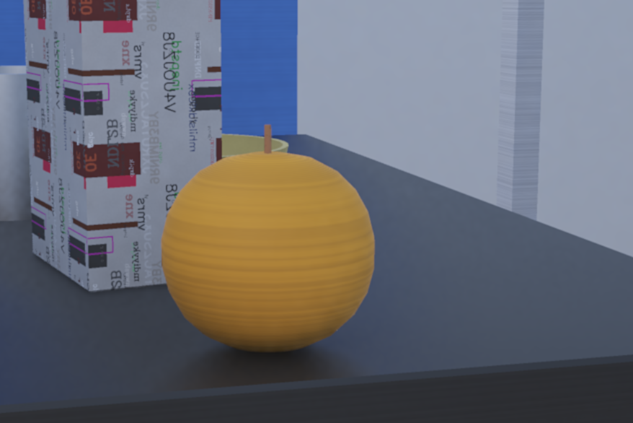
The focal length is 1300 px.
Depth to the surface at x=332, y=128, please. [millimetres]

~4162 mm.

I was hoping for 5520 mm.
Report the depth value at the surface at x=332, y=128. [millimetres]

~4162 mm.

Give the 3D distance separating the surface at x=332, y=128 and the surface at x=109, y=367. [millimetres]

~3725 mm.

